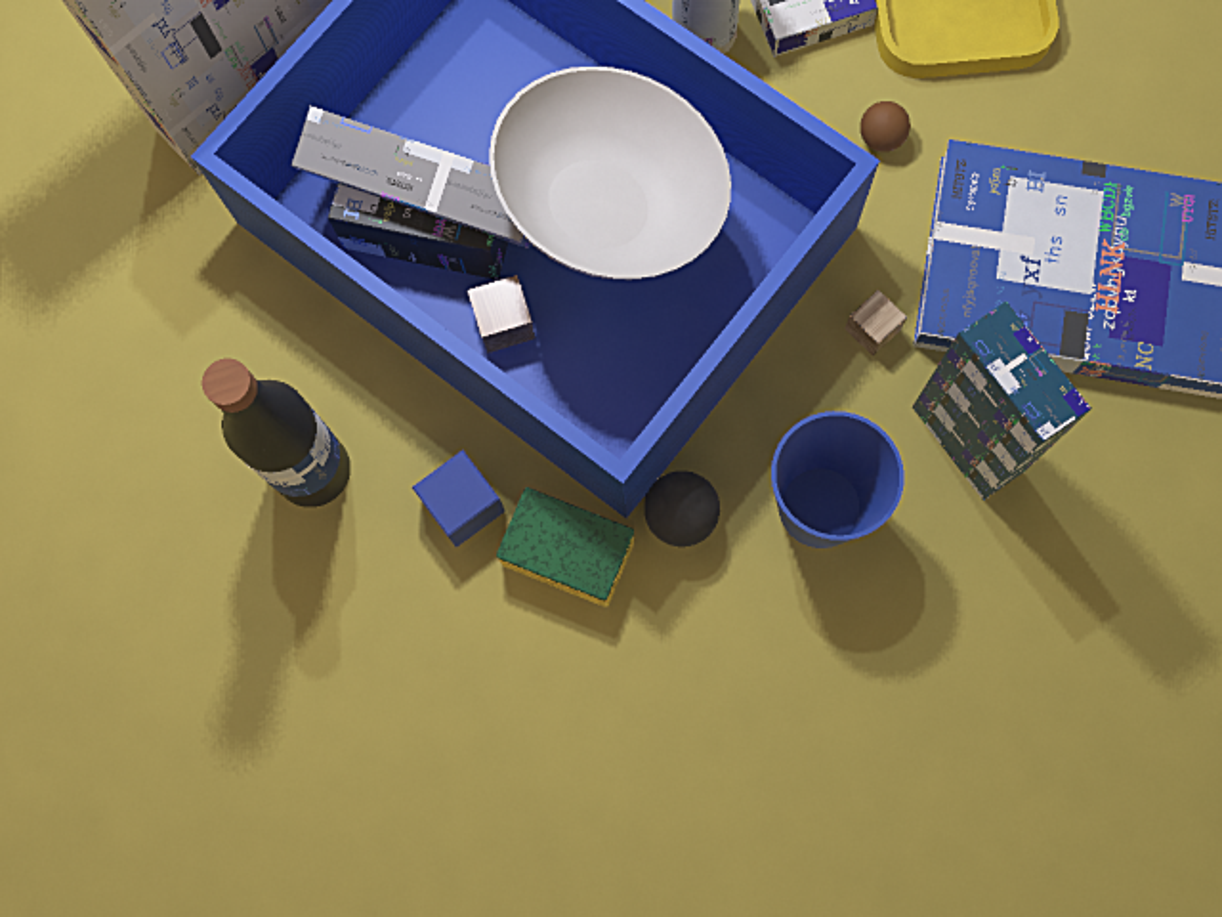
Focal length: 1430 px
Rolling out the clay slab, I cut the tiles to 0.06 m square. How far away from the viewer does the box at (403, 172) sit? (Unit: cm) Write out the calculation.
True size: about 4.6 cm
Opposite edges: (409, 208), (429, 148)
Size in the image = sqrt((429 - 409)^2 + (208 - 148)^2) = 63 px
Distance = focal length * true size / size in the image = 1430 * 4.6 / 63 = 104.4 cm
